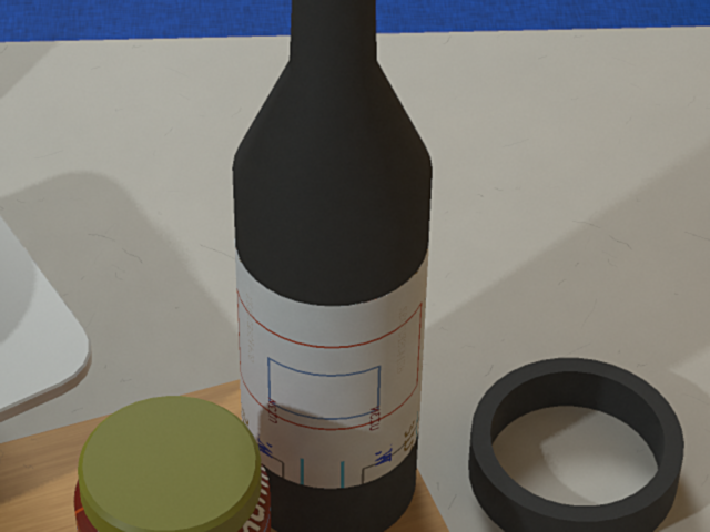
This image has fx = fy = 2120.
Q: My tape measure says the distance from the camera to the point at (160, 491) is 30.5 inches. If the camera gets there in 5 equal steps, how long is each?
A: 6.1 inches
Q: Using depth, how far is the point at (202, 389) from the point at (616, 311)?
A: Roughly 7.9 inches
